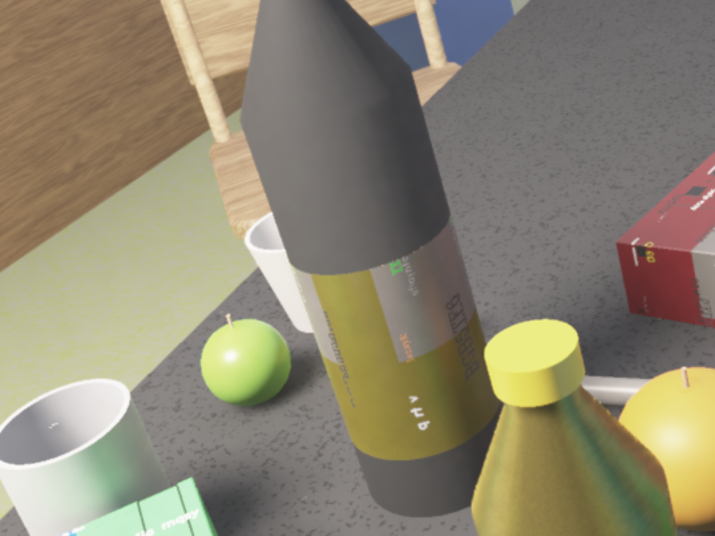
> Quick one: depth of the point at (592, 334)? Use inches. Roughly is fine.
28 inches, roughly.
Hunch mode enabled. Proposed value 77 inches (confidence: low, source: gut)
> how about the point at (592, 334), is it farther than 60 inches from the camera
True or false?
false
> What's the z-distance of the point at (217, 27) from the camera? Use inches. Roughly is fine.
Estimated at 69 inches.
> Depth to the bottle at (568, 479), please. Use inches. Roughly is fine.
The bottle at (568, 479) sits about 14 inches away.
